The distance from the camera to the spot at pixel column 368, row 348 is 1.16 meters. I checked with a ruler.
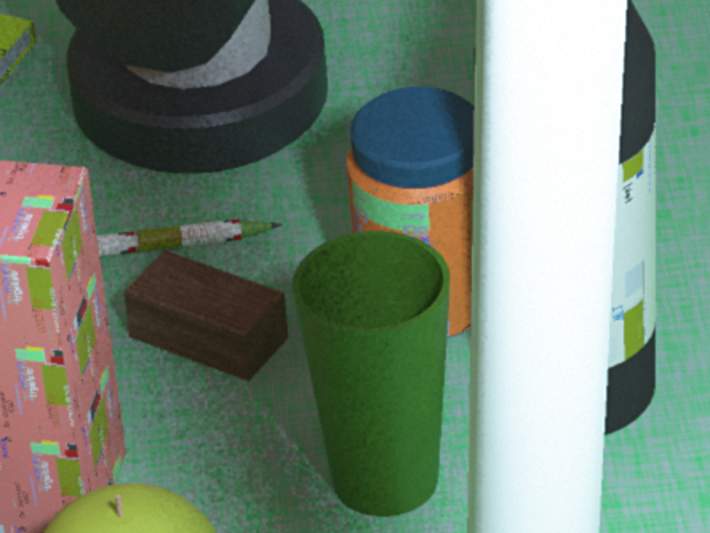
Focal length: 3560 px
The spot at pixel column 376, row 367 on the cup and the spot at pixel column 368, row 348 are 0.01 meters apart.
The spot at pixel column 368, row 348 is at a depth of 1.16 meters.
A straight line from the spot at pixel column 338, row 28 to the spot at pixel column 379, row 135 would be 0.2 meters long.
